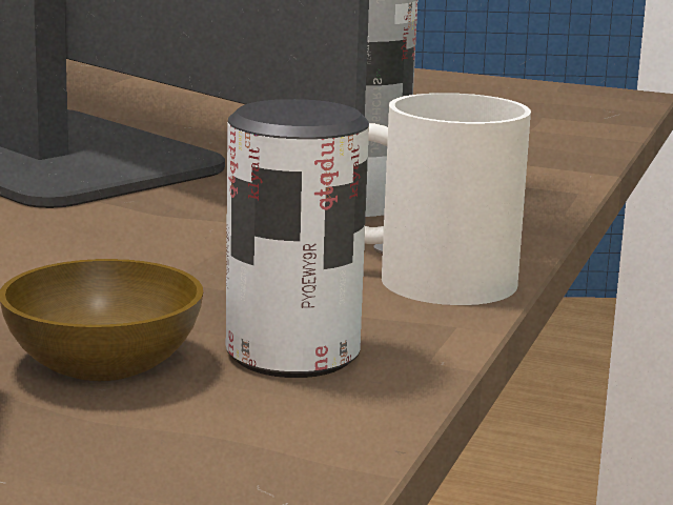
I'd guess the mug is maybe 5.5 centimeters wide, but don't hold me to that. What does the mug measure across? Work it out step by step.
Depth ≈ 78.5 cm
Endpoints: (385, 193), (522, 204)
Size in the image = sqrt((522 - 385)^2 + (204 - 193)^2) = 137 px
Focal length ≈ 1430 px
Actual size = depth * size in the image / focal length = 78.5 * 137 / 1430 = 7.5 cm
